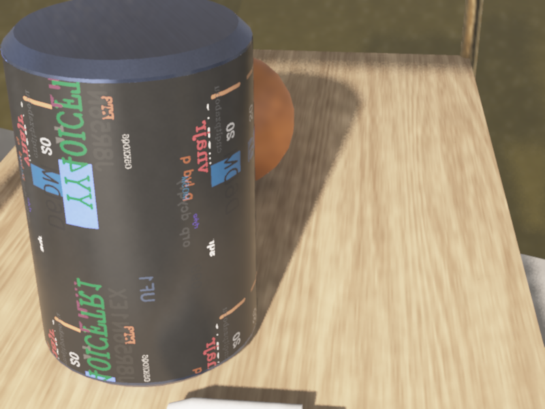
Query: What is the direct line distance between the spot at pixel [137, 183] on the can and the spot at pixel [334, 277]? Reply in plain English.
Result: About 11.8 cm apart.
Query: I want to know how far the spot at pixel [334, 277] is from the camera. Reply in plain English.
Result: Depth: 34.9 cm.
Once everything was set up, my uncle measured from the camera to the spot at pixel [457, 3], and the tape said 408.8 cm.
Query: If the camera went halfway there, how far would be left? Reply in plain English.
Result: That would be 204.4 cm.
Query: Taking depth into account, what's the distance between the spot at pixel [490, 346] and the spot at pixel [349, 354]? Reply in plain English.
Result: It comes to 4.8 cm.
